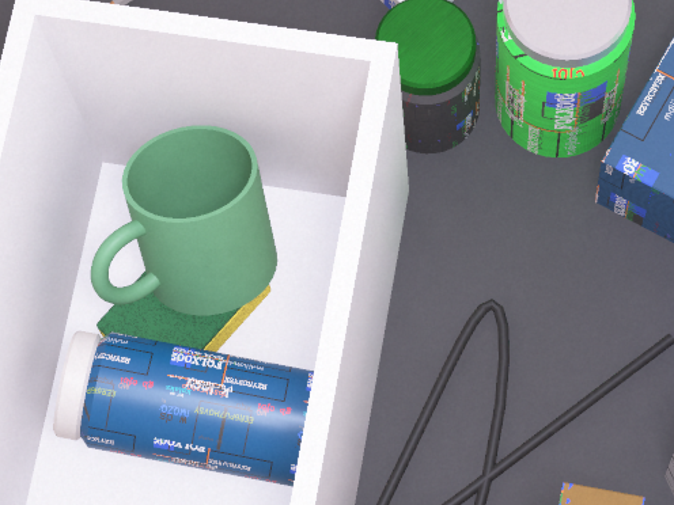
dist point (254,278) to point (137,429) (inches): 4.3
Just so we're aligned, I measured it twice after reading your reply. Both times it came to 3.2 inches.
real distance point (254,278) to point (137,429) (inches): 3.2
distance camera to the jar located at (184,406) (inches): 34.8
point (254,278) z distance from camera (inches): 35.9
